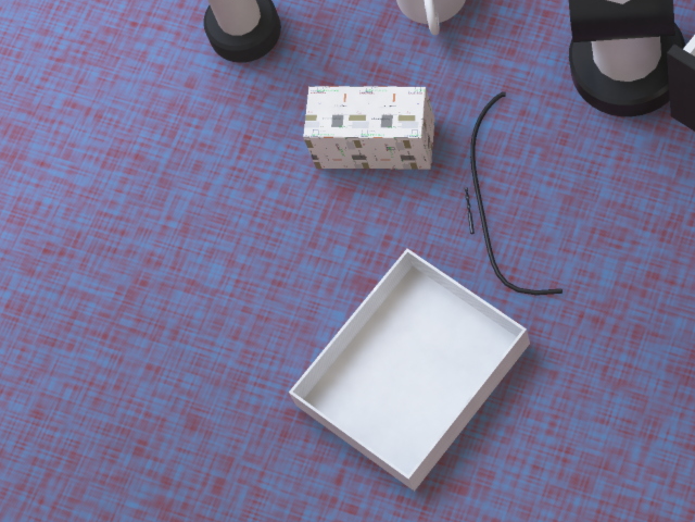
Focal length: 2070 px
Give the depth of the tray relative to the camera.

It's about 7 feet away.

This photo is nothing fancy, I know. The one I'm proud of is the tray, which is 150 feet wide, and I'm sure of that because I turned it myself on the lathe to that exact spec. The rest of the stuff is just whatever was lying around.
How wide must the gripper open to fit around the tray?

It looks closer to 0.6 feet, so I'd double-check that 150 feet.

